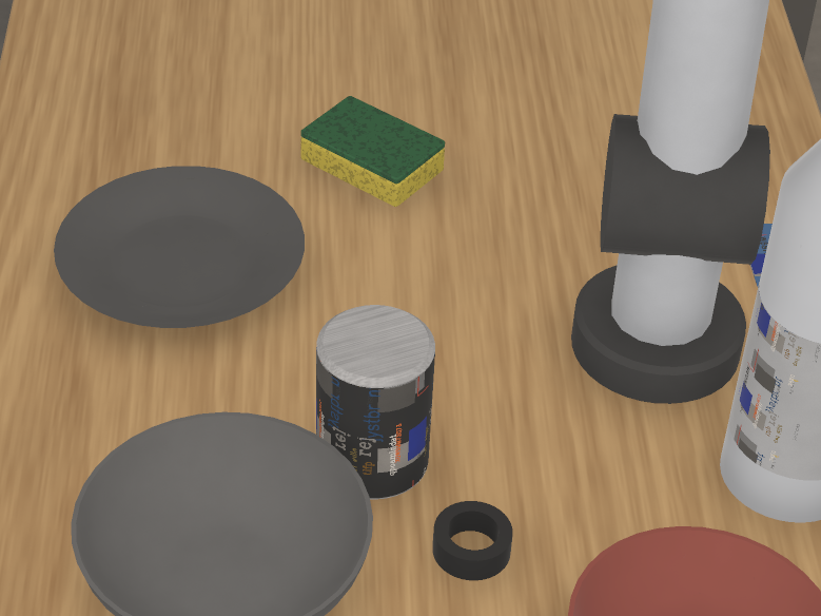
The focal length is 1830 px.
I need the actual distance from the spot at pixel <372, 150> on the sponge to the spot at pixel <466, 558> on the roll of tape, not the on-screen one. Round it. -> I get 40 centimeters.
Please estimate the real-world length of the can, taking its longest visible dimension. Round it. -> around 13 centimeters
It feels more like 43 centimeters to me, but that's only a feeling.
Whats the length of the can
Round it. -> Roughly 13 centimeters at its longest.
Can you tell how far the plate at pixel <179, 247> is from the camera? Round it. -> Close to 136 centimeters.
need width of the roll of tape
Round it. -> 5 centimeters wide.
